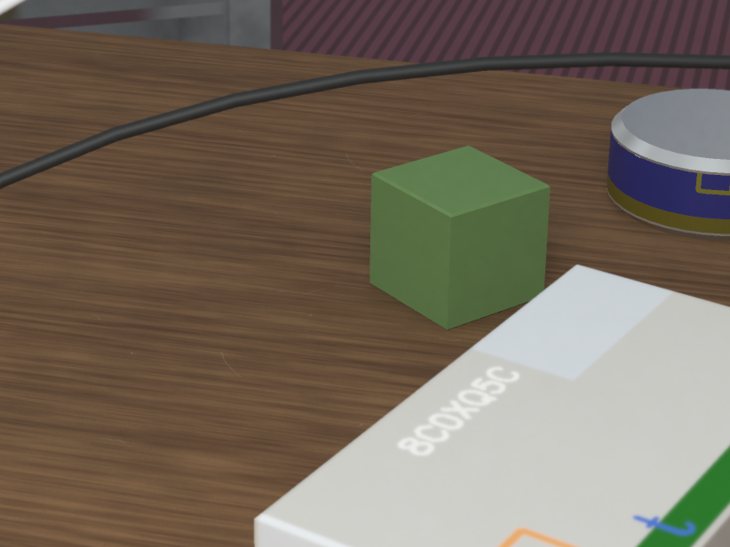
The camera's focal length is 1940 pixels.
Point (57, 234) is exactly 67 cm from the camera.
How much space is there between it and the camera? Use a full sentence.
The camera is separated from point (57, 234) by 67 cm.
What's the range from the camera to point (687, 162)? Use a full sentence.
The distance between the lens and point (687, 162) is 66.1 cm.
